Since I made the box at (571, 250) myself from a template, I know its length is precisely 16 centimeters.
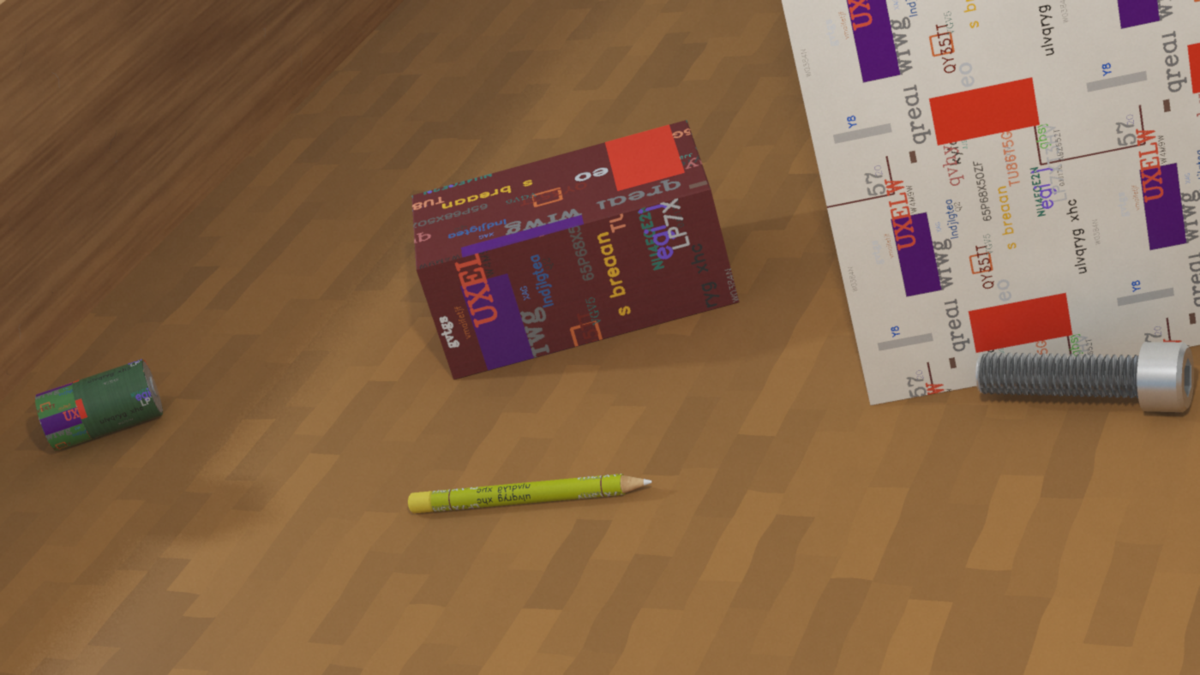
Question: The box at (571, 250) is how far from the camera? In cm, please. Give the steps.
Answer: True span = 16.0 cm (from the question)
Endpoints: (422, 290), (716, 210)
Span in the image = √((716 − 422)² + (290 − 210)²) = 305 px
Focal length ≈ 2090 px
Depth = focal length × true span / span in the image = 2090 × 16.0 / 305 = 109.6 cm
